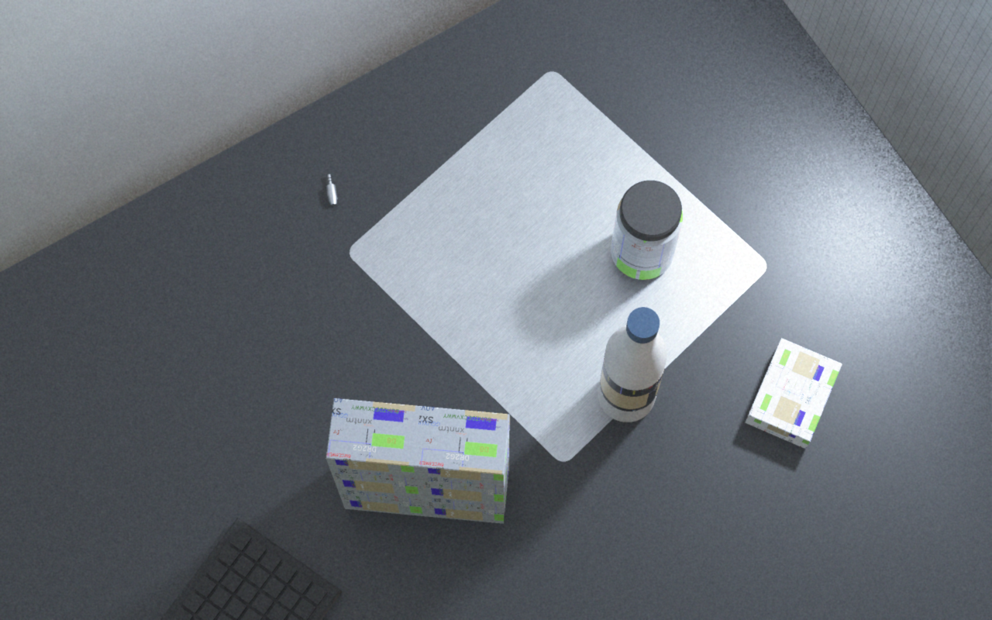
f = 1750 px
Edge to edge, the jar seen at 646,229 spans 7 cm.
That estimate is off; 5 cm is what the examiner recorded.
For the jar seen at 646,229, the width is 5 cm.
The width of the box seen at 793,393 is 5 cm.
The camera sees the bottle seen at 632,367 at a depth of 125 cm.
